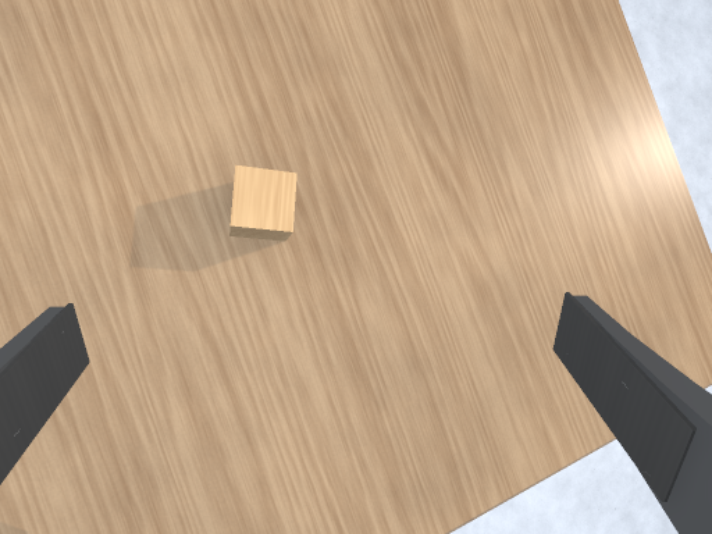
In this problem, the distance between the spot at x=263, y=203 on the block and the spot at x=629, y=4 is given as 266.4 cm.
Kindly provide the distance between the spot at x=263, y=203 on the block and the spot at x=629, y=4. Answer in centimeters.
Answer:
266.4 cm
